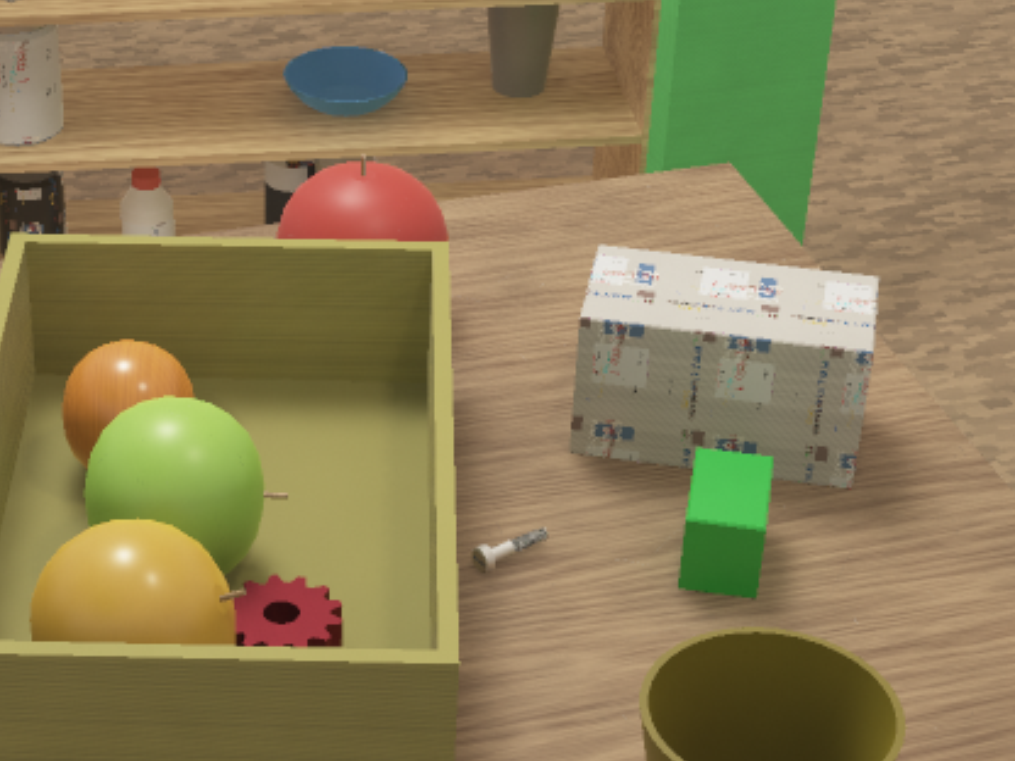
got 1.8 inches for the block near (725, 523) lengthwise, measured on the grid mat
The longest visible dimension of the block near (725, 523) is 1.8 inches.
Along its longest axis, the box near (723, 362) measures 3.7 inches.
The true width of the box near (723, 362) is 2.5 inches.
